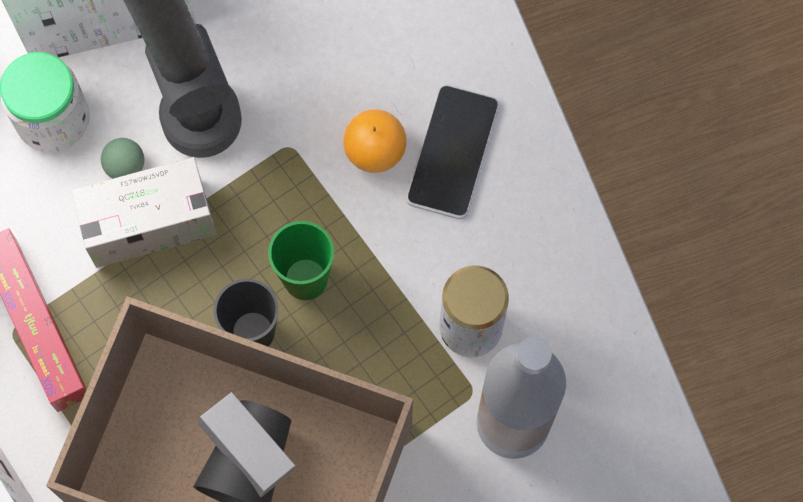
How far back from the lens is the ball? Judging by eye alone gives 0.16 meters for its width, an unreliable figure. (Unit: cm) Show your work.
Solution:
Real span ≈ 4.4 cm
Edge pixels: (101, 162), (141, 151)
Span in the image = √((141 - 101)² + (162 - 151)²) = 41 px
Focal length ≈ 1810 px
Distance from the camera = focal length × real span / span in the image = 1810 × 4.4 / 41 = 194.2 cm
